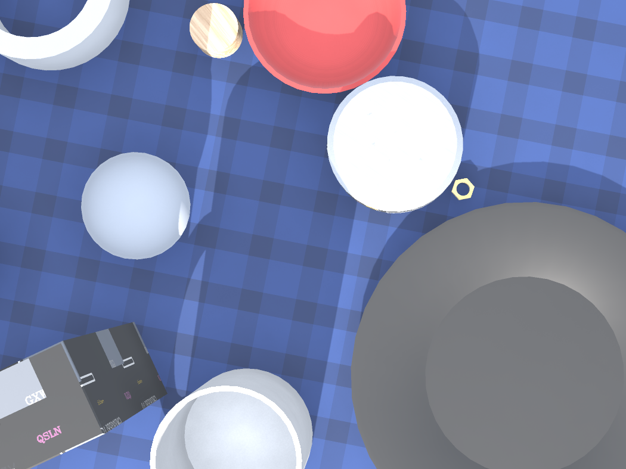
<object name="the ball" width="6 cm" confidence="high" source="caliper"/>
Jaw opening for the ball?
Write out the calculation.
True span ≈ 6.0 cm (given)
No estimate is needed, so the answer is 6.0 cm.
